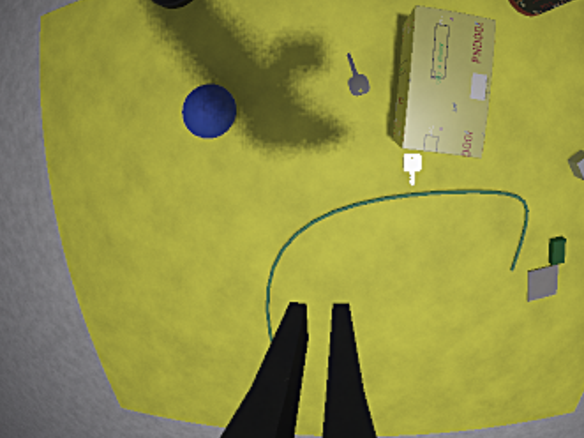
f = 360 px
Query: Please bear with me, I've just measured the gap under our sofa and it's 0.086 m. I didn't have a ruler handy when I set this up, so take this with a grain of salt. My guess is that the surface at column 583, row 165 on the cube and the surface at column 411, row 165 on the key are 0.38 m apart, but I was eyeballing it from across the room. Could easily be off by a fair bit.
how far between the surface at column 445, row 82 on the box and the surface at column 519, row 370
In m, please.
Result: 0.527 meters.
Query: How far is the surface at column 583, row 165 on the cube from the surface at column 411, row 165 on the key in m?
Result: 0.253 meters.
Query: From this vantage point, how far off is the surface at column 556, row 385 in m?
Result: 0.528 meters.
